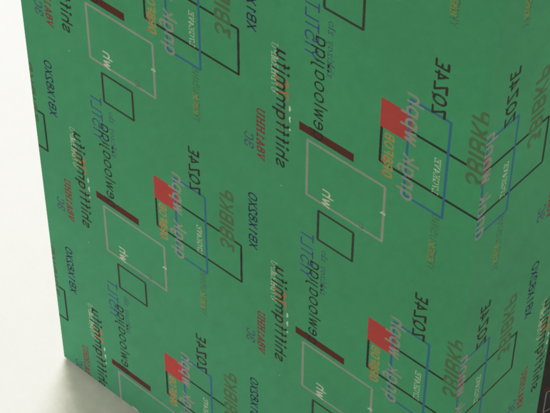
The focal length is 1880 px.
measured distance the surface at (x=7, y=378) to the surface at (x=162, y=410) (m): 0.071
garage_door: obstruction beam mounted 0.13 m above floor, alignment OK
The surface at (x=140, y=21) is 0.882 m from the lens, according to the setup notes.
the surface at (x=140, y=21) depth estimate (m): 0.882
